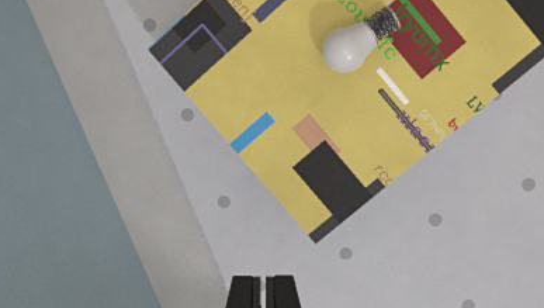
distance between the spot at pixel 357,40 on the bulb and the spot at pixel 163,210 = 79 centimetres
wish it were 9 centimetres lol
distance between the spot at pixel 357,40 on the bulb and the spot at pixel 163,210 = 79 centimetres
